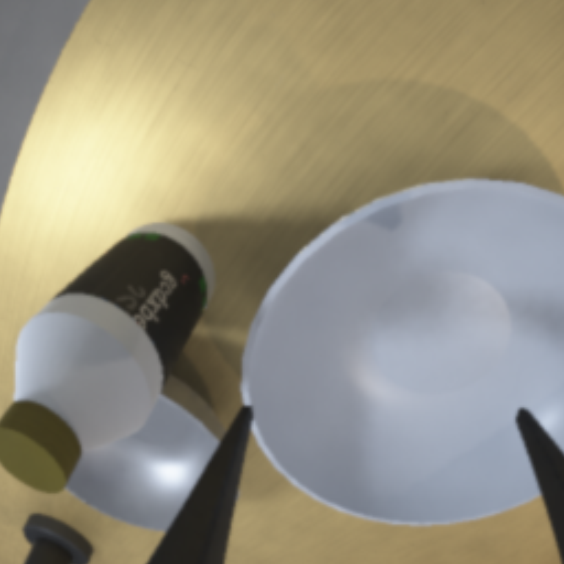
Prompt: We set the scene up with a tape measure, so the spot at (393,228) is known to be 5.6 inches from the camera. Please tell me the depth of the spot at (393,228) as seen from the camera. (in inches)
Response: 5.6 inches.

